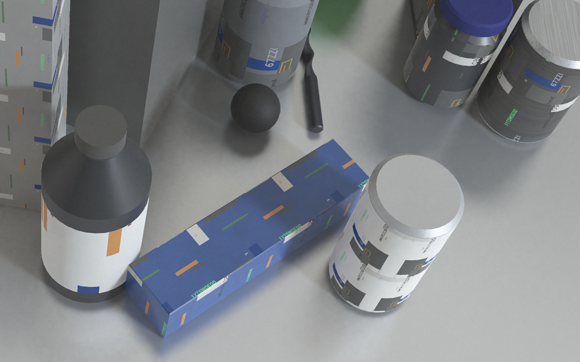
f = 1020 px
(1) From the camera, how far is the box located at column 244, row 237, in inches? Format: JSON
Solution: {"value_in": 28.4}
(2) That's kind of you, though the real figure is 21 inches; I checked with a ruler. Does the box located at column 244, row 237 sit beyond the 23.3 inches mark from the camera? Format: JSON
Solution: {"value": false}
